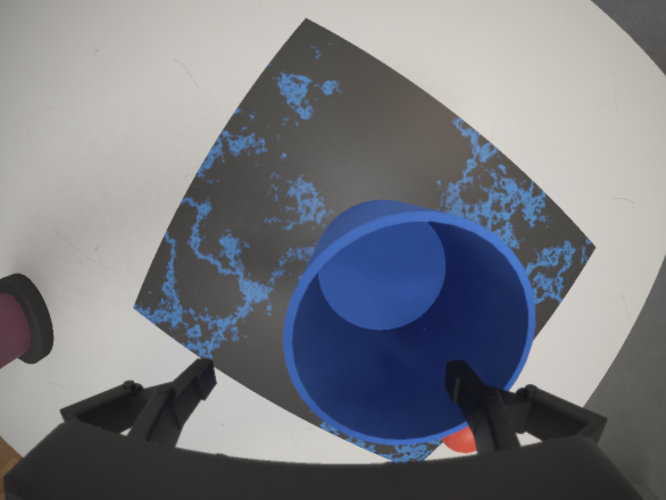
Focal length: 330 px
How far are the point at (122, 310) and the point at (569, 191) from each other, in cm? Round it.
I'd say 35 cm.
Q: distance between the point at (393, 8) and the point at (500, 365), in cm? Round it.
Somewhere around 22 cm.
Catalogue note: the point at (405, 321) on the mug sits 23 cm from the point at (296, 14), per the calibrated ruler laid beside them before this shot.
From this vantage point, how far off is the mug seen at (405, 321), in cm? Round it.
22 cm.
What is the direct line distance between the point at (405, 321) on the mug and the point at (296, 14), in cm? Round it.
Based on your figure, 23 cm.
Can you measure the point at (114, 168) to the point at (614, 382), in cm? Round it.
It comes to 204 cm.
